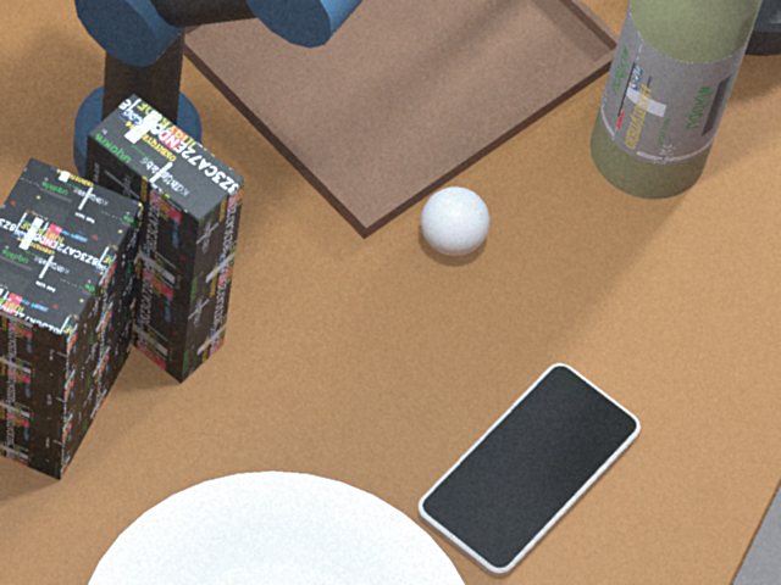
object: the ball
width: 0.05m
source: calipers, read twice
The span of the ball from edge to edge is 0.05m.
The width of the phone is 0.08m.
